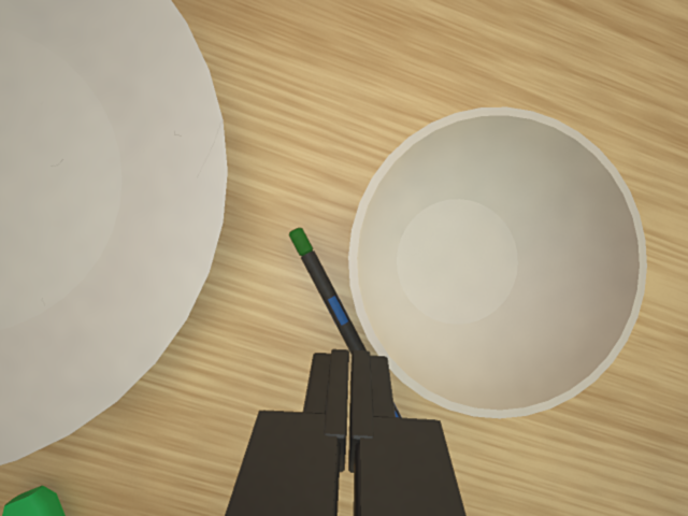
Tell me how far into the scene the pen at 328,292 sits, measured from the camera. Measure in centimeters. Maybe 13.5 centimetres.
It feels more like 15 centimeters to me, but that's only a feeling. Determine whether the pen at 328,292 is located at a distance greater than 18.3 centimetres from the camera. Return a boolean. False
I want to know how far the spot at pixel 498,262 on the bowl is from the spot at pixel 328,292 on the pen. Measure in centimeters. About 8.3 centimetres, straight-line.
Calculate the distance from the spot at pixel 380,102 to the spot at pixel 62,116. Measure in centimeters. approx 14.1 centimetres
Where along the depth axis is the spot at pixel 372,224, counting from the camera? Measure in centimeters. The camera is 12.2 centimetres from the spot at pixel 372,224.
